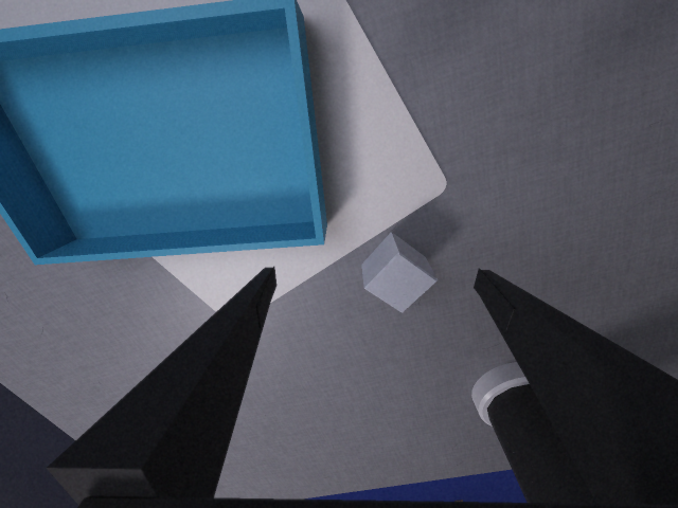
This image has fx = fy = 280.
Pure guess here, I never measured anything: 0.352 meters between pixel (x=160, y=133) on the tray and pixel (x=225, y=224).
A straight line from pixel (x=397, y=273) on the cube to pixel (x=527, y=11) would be 0.177 meters long.
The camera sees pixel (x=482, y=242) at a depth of 0.234 meters.
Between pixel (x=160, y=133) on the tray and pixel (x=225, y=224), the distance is 0.076 meters.
